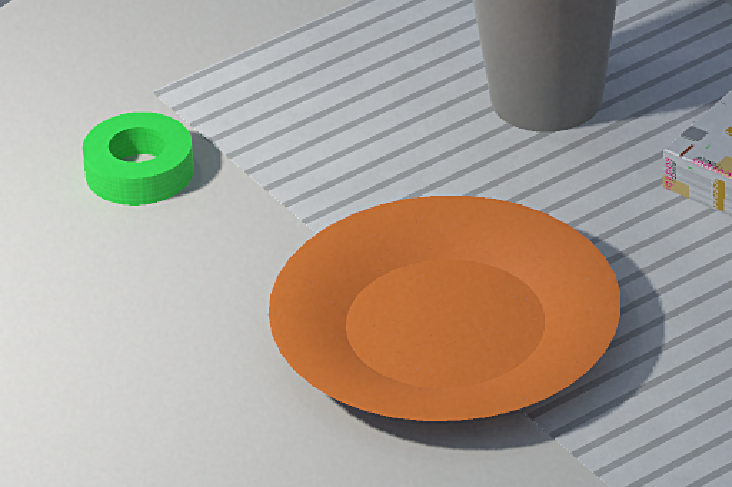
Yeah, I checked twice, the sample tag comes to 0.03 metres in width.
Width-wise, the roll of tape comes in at 0.06 metres.
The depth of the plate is 2.11 metres.
